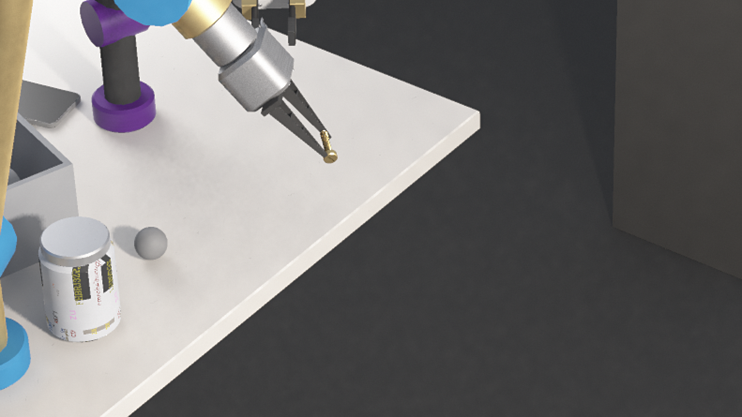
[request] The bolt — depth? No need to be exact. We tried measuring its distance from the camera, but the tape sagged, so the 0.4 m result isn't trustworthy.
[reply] 2.9 m
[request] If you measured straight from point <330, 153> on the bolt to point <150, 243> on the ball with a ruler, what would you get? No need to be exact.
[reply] 0.5 m
